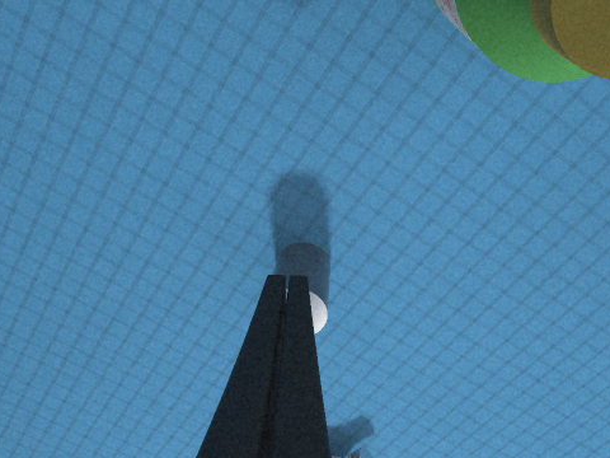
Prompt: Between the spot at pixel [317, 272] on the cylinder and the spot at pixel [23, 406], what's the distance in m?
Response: 0.202 metres

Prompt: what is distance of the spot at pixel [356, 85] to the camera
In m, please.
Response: 0.205 metres

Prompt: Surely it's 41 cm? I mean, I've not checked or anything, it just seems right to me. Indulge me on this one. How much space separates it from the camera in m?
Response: 0.205 metres

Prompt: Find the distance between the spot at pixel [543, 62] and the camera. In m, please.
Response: 0.113 metres

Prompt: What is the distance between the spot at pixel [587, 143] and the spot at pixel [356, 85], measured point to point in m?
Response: 0.094 metres

